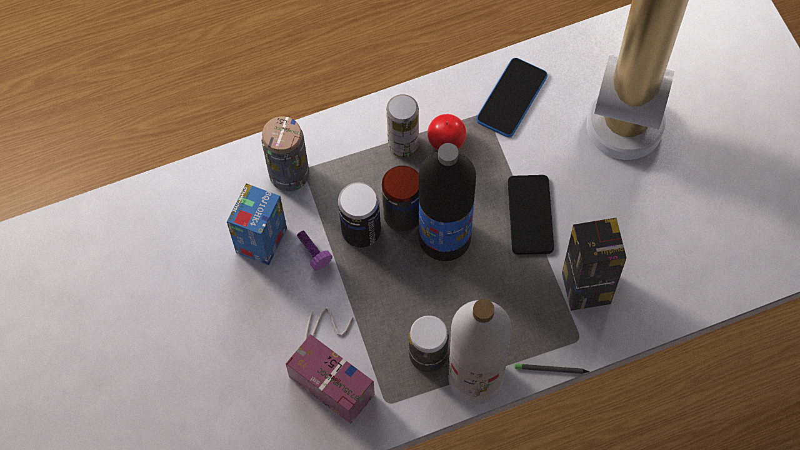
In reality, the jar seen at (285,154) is 0.07 metres wide.
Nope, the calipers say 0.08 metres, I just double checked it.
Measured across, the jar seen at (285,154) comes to 0.08 metres.
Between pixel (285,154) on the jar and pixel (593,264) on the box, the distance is 0.64 metres.
